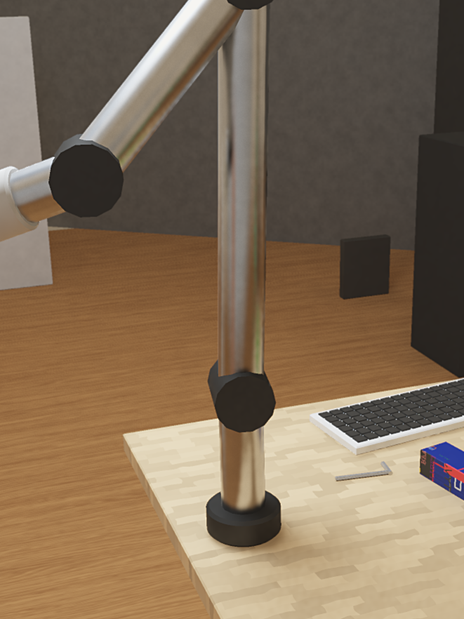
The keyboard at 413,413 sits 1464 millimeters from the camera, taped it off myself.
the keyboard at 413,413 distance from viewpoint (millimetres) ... 1464
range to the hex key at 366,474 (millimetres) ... 1305
